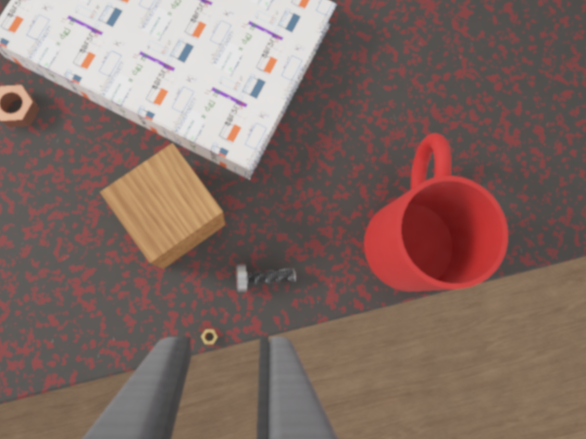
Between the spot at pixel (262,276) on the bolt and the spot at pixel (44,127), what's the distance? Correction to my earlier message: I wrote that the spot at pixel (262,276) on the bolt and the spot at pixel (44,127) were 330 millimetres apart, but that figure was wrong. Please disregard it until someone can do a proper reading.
195 millimetres.
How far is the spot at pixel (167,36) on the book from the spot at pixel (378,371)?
991 millimetres.
